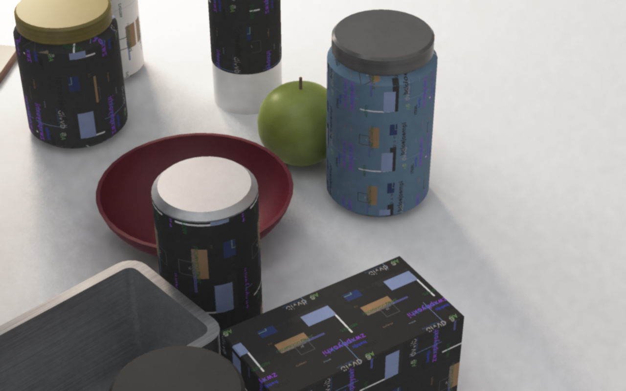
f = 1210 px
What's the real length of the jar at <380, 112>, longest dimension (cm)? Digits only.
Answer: 15.4
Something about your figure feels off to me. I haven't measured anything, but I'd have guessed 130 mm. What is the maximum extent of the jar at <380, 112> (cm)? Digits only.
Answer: 15.4
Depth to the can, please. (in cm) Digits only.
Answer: 72.8
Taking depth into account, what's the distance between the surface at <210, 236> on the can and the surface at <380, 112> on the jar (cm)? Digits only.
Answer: 18.5
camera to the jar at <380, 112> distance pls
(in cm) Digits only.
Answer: 85.2
